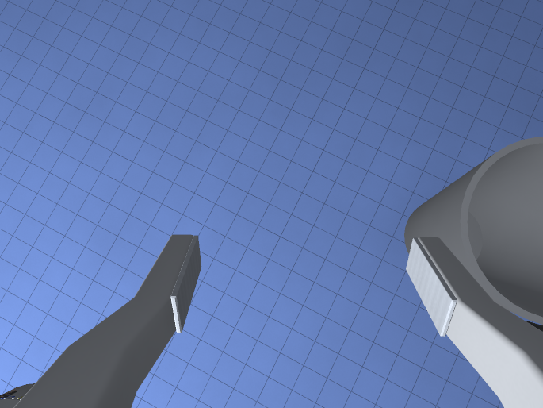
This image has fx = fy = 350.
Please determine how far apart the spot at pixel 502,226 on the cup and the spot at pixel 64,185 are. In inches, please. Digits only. 12
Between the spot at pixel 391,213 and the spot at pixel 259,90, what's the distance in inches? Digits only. 5
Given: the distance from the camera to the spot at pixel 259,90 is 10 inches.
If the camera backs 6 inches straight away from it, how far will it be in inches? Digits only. 16
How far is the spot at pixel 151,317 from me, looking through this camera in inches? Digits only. 3
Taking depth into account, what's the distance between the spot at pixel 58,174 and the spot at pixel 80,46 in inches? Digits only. 4
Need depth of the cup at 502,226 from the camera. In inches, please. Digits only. 8
